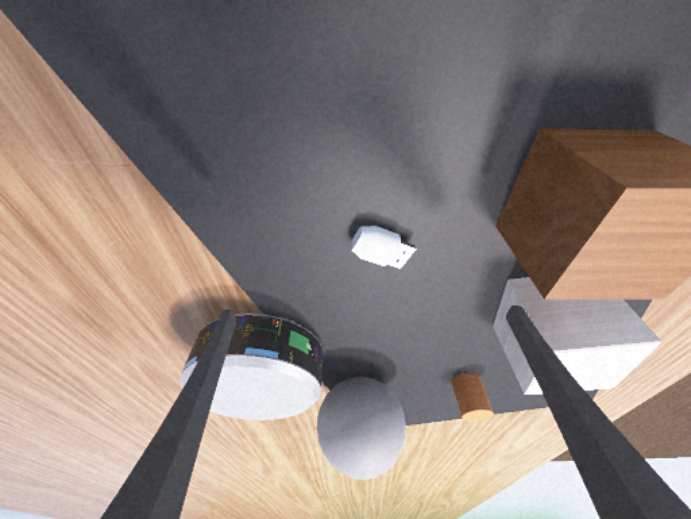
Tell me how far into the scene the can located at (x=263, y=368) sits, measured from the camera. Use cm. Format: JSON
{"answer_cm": 15.5}
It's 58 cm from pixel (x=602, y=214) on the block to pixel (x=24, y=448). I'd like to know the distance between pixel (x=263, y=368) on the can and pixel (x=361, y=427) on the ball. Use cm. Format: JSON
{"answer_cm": 8.1}
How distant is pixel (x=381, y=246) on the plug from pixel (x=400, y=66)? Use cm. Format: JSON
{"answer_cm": 6.7}
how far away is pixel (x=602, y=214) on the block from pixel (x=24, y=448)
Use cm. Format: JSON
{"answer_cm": 58}
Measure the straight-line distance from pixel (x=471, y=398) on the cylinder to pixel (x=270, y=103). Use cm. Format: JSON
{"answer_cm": 23.3}
